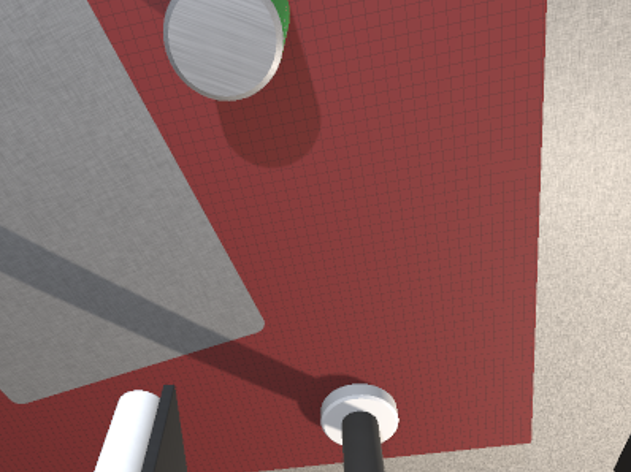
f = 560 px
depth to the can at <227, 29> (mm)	343
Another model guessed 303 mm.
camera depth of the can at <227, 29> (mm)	343
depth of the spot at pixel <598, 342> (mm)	1783
